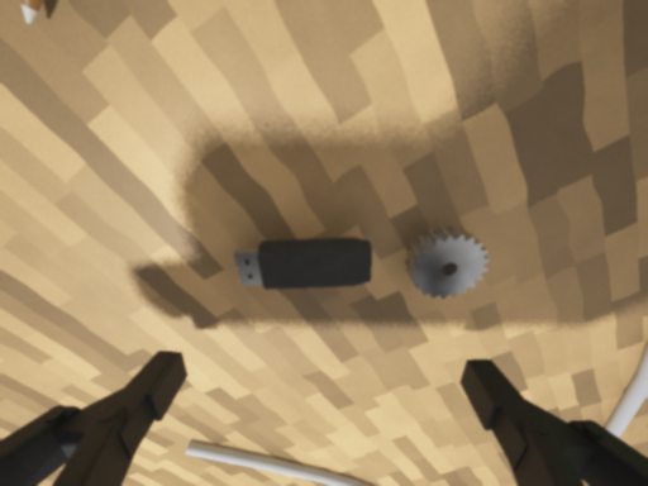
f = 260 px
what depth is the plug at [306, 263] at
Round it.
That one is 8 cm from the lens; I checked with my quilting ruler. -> 8 cm.
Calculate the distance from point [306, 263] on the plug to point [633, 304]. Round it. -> 13 cm.
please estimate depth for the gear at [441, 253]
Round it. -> 8 cm.
